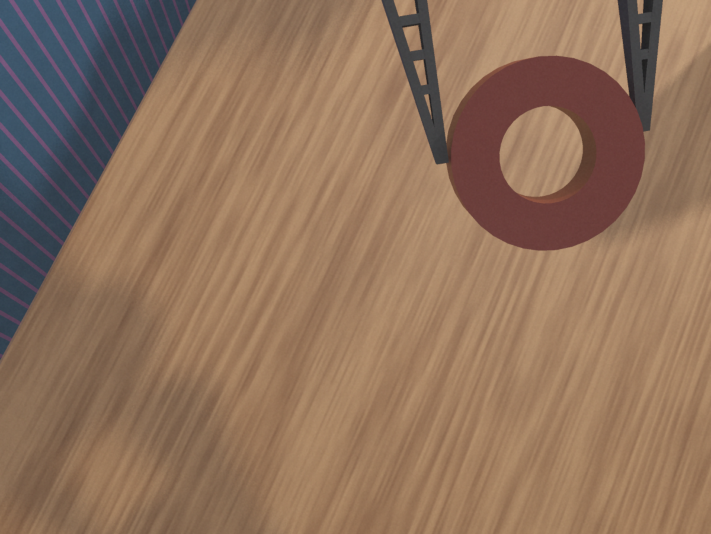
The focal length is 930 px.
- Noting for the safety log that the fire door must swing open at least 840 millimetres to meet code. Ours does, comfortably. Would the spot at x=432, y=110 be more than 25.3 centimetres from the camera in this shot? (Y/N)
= Y
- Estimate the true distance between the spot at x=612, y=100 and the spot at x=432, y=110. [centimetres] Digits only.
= 5.9
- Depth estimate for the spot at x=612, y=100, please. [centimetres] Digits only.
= 30.2
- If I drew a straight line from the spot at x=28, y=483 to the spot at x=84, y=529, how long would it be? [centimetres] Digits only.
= 3.7
